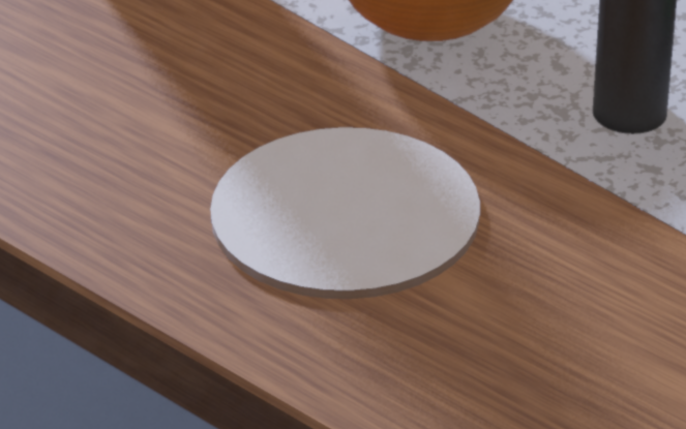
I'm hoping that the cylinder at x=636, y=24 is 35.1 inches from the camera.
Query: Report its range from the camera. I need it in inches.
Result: 32.7 inches
